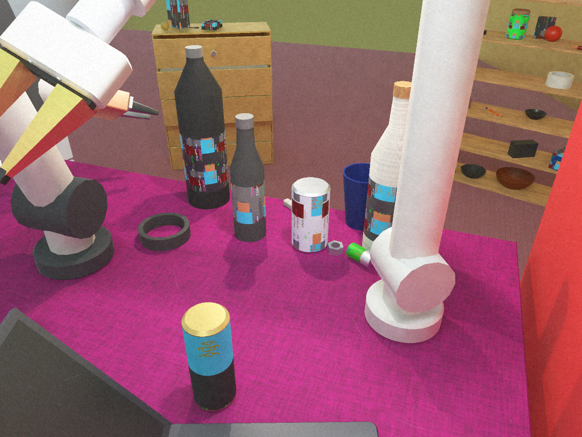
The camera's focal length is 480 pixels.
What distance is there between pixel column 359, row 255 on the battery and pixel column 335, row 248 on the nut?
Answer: 4.8 centimetres
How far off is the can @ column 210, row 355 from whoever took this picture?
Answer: 52.4 centimetres
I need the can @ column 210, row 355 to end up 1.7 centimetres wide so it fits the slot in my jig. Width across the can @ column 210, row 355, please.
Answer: 5.1 centimetres
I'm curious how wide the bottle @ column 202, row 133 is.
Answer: 8.5 centimetres
